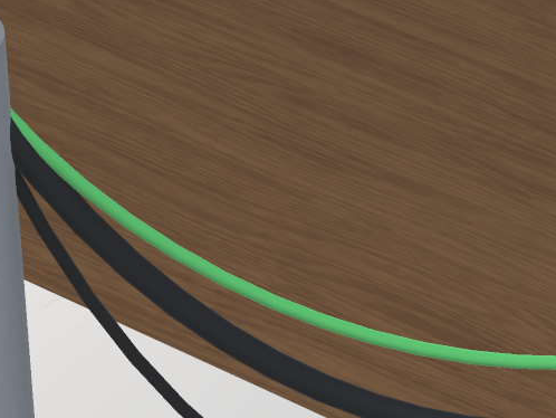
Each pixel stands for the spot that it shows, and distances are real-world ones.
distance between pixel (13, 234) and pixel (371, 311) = 171.3cm.
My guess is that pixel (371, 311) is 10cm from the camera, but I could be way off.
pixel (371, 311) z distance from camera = 243.8cm.
